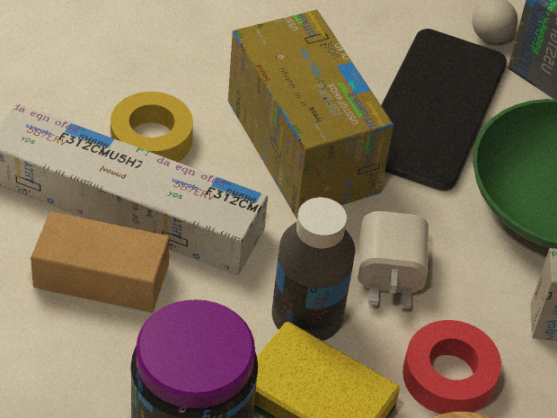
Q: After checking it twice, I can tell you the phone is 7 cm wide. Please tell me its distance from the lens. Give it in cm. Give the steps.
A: True span = 7.0 cm (as stated)
Endpoints: (389, 89), (479, 127)
Span in the image = √((479 − 389)² + (127 − 89)²) = 98 px
Focal length ≈ 1470 px
Depth = focal length × true span ÷ span in the image = 1470 × 7.0 ÷ 98 = 105.0 cm
